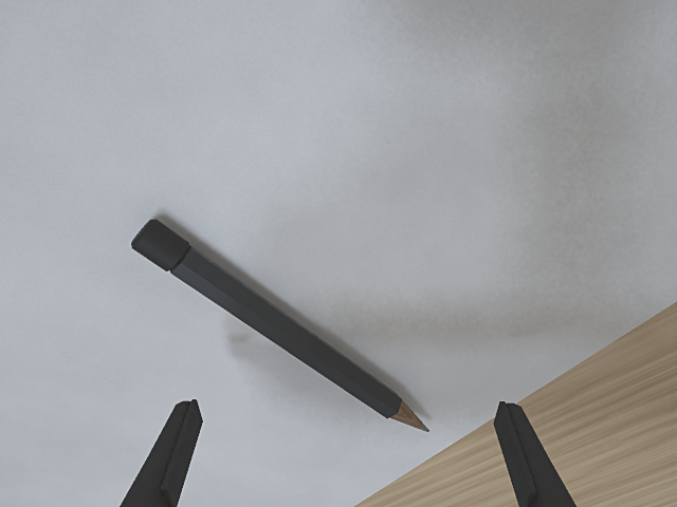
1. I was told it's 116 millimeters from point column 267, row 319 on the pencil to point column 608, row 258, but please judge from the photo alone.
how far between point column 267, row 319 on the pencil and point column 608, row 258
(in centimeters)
approximately 10.3 centimeters
